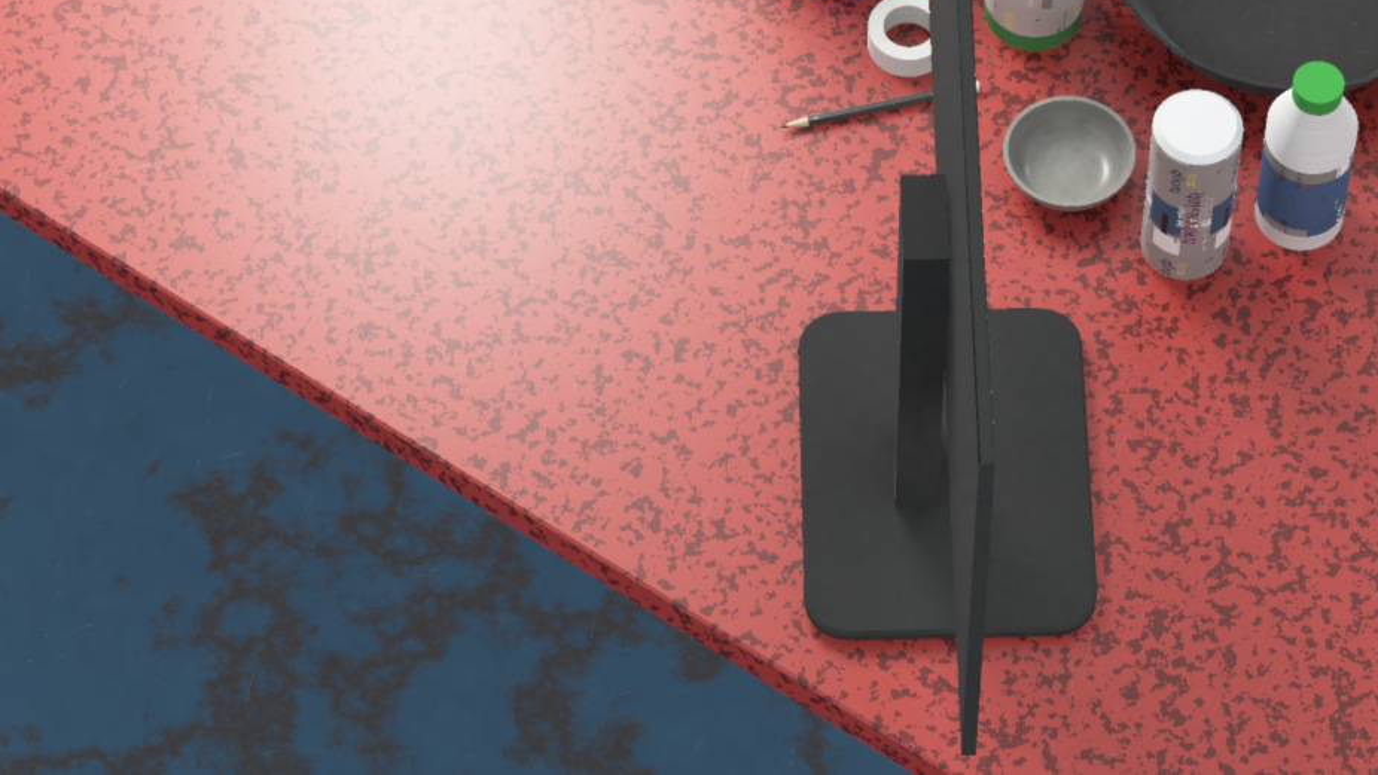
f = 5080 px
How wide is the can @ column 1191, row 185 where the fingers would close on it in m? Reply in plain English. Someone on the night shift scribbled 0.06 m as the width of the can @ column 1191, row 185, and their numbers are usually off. Somewhere near 0.05 m.
